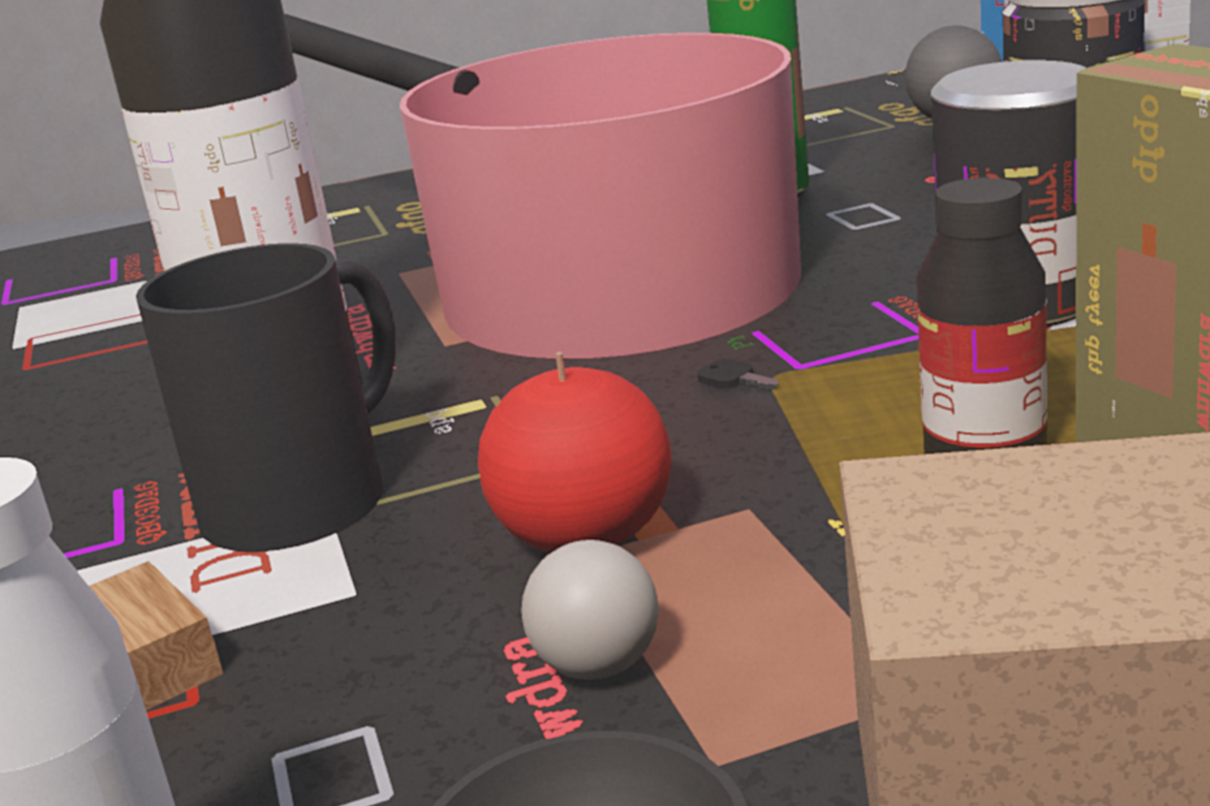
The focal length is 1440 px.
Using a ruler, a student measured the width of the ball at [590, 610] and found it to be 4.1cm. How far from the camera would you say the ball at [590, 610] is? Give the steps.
Actual size ≈ 4.1 cm (as stated)
Edge pixels: (522, 610), (658, 610)
Size in the image = 658 − 522 = 136 px
Depth = focal length × actual size / size in the image = 1440 × 4.1 / 136 = 43.4 cm
